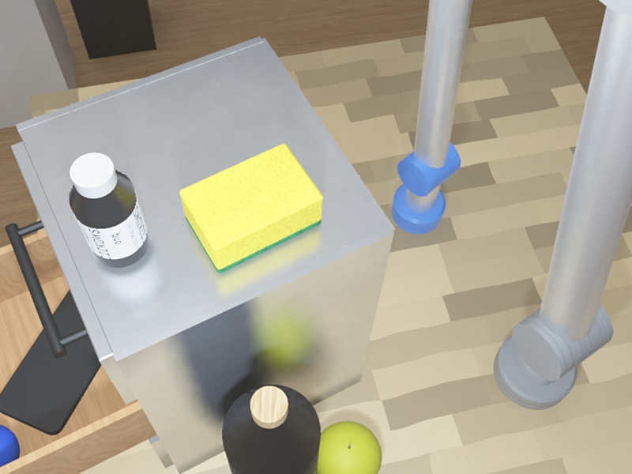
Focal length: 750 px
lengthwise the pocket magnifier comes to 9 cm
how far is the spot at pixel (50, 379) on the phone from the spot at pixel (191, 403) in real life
Straight line: 17.9 cm.

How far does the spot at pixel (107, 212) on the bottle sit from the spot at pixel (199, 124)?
Just about 16.8 cm.

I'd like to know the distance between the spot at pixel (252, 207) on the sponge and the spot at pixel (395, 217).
It's about 48.4 cm.

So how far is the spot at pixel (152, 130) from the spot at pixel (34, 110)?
Roughly 55.6 cm in a straight line.

